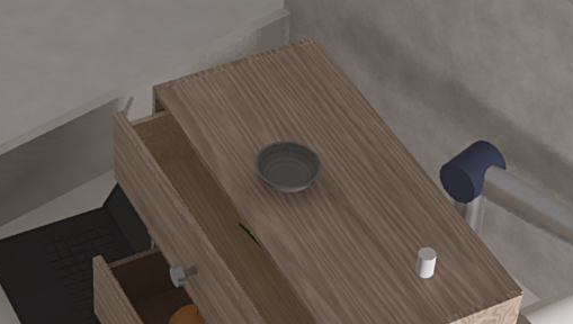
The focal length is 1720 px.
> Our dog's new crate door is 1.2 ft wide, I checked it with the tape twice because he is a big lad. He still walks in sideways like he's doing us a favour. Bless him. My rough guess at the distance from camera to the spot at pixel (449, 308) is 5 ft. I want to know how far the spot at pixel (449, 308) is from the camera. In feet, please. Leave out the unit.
6.3
